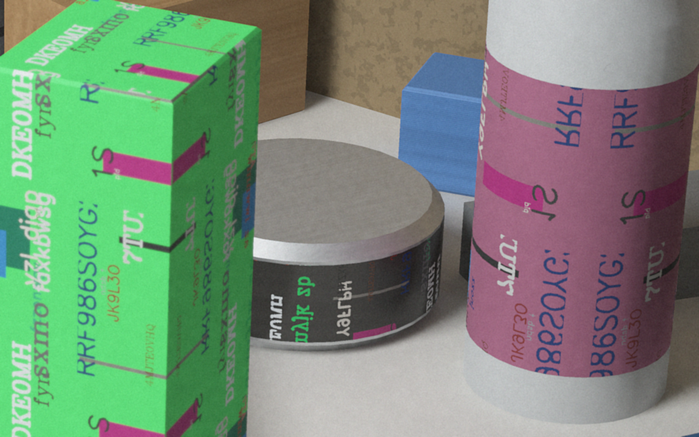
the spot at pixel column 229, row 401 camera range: 64.6cm
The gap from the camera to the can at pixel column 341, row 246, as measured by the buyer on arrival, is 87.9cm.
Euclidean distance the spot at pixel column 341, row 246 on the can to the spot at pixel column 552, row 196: 7.6cm
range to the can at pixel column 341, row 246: 87.9cm
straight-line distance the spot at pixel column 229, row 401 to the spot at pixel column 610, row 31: 20.9cm
